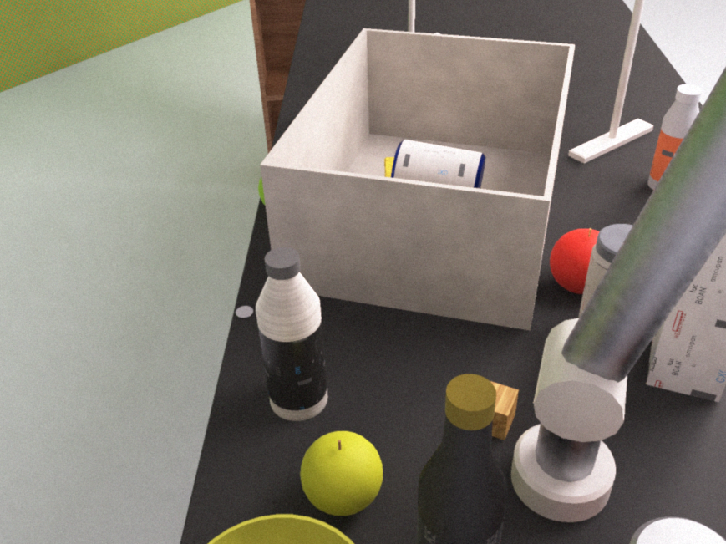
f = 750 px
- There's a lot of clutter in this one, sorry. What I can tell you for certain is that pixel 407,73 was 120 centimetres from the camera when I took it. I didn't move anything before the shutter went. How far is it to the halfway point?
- 60 centimetres
